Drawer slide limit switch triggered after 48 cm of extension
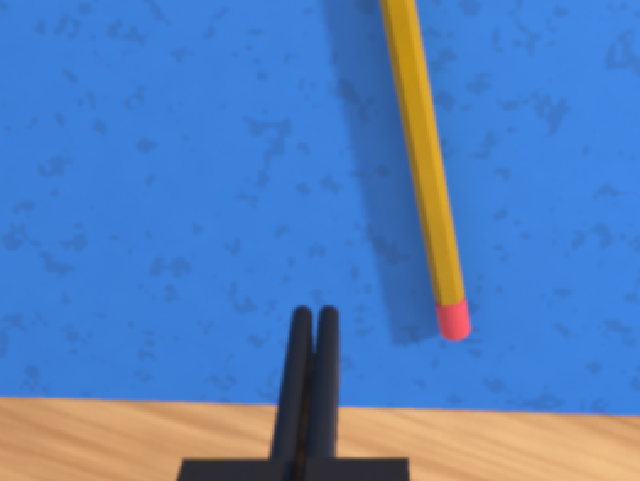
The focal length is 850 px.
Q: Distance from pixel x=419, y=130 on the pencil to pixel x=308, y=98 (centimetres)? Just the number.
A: 3.2
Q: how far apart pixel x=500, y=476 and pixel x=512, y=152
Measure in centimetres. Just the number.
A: 11.5
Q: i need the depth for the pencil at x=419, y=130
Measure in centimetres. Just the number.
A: 22.2
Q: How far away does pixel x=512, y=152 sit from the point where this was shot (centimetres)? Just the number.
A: 23.1
